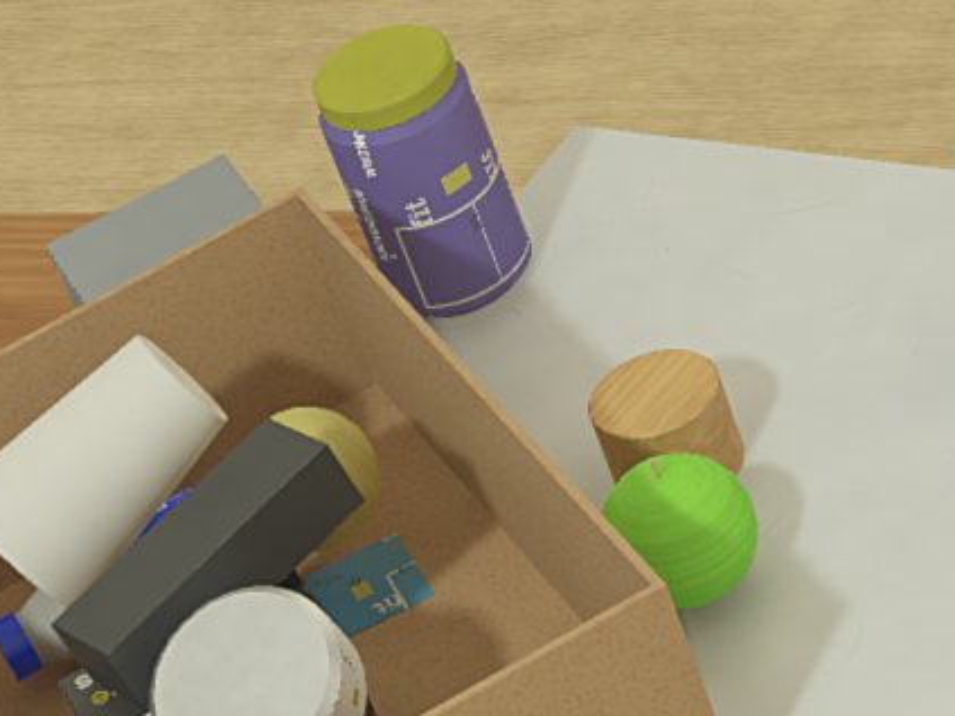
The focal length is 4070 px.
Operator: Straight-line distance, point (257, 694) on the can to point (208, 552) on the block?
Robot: Somewhere around 0.08 m.
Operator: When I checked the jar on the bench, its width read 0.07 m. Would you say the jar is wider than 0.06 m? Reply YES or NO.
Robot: YES
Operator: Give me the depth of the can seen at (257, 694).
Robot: The camera is 1.59 m from the can seen at (257, 694).
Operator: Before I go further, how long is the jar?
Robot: It's 0.14 m long.
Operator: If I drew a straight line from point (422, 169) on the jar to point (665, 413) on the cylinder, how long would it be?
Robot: I get 0.2 m.
